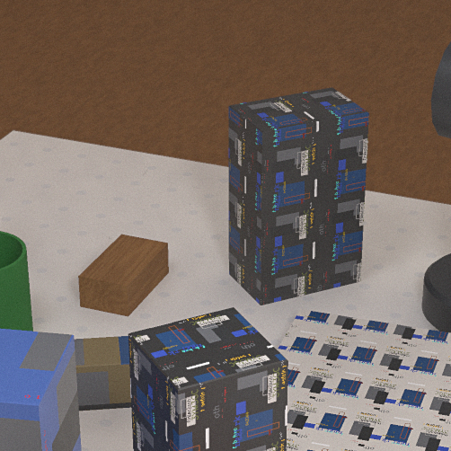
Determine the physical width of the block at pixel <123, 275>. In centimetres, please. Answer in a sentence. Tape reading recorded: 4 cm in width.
It's 4 centimeters, as stated.

